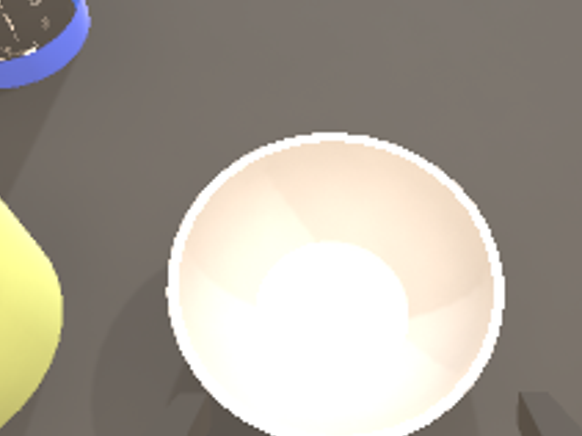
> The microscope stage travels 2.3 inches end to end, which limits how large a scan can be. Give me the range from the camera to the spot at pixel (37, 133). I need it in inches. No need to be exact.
11
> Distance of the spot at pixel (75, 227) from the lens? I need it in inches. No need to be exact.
10
